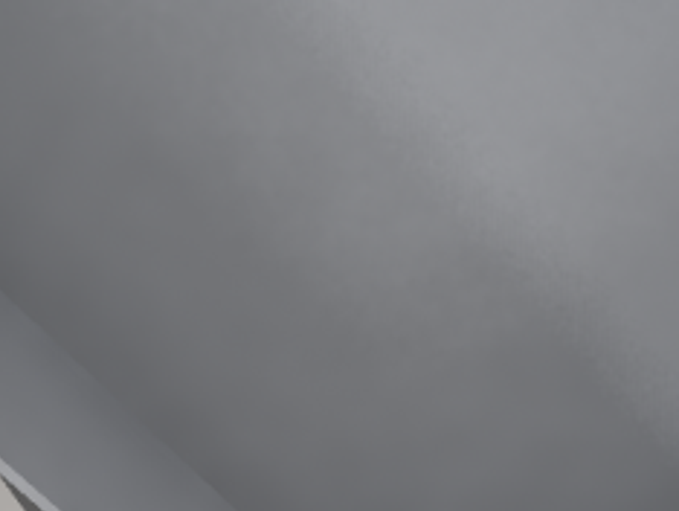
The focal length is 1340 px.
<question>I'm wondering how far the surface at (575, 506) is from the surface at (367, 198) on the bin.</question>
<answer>About 93 millimetres.</answer>
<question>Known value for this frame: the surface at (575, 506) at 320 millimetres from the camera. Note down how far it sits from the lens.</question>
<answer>320 millimetres.</answer>
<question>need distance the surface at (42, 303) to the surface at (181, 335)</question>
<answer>About 31 millimetres.</answer>
